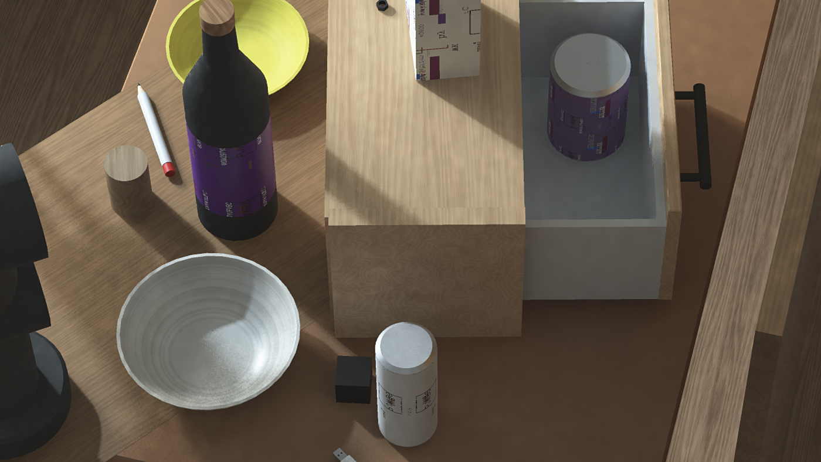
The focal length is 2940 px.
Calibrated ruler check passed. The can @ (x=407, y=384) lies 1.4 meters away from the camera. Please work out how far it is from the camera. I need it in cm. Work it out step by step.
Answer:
Depth ≈ 140.0 cm (given)
Answer: 140.0 cm
